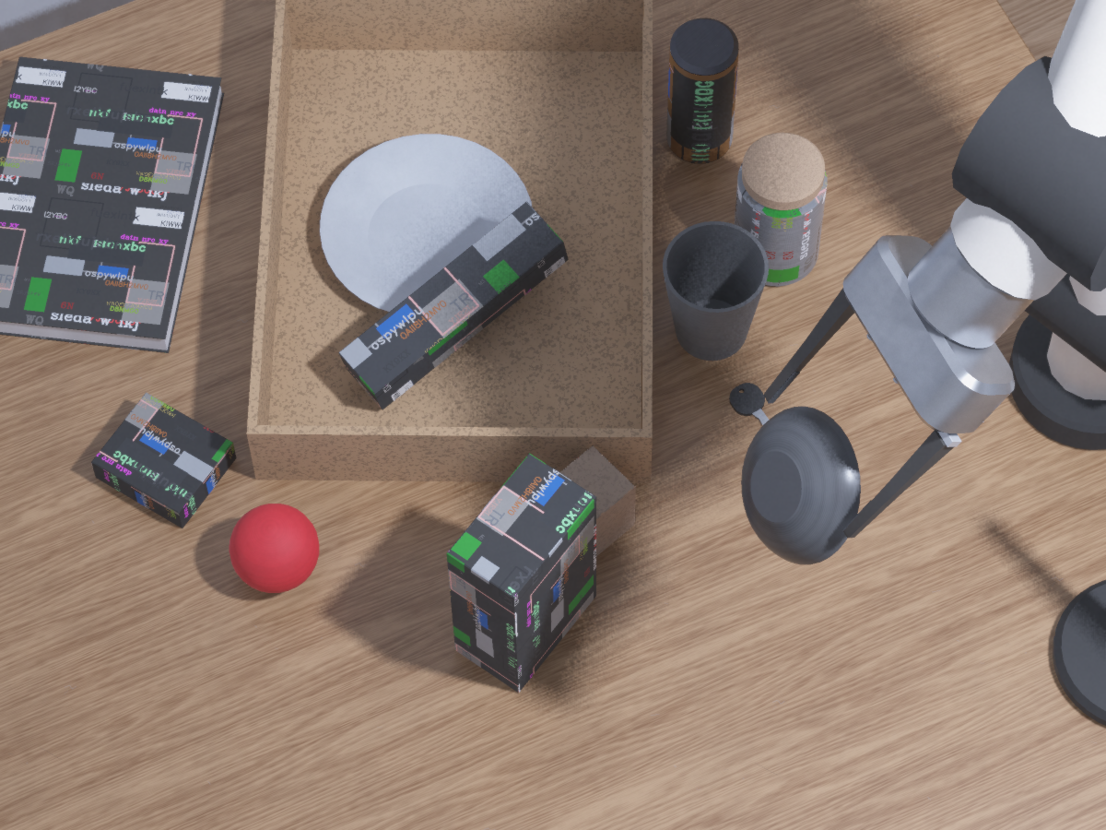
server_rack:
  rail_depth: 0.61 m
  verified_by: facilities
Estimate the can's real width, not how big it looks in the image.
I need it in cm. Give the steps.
Distance ≈ 250.7 cm
Opposite edges: (669, 88), (735, 93)
Span in the image = √((735 − 669)² + (93 − 88)²) = 66 px
Focal length ≈ 3230 px
Physical span = distance × span in the image ÷ focal length = 250.7 × 66 ÷ 3230 = 5.1 cm
